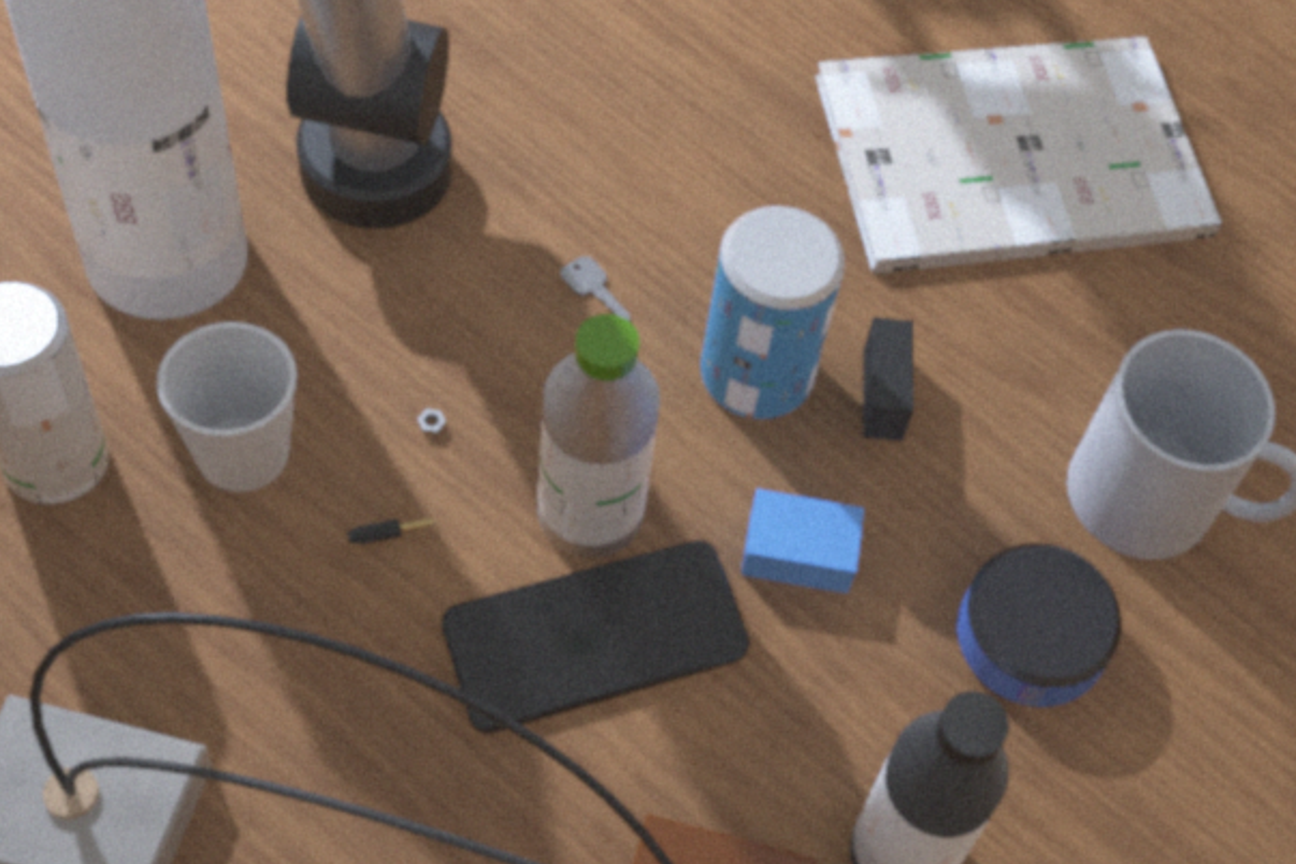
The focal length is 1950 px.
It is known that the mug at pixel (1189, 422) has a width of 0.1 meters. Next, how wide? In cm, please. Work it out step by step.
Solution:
True size = 10.0 cm (from the question)
So the width is 10.0 cm.
